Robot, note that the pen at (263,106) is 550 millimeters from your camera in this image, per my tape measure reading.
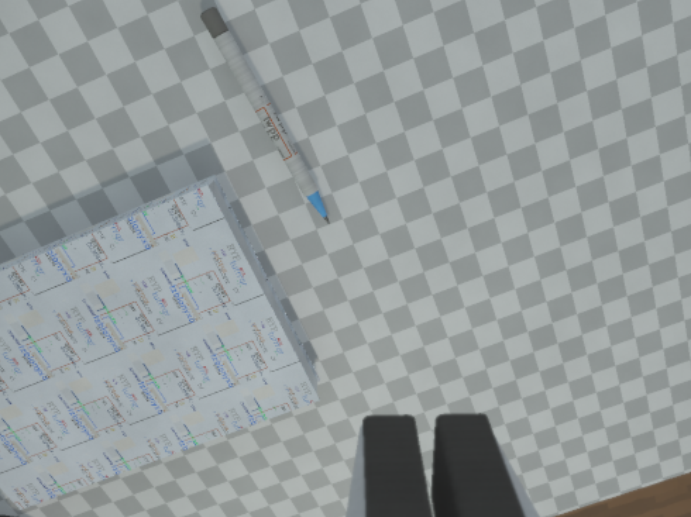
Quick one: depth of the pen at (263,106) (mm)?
550 millimeters
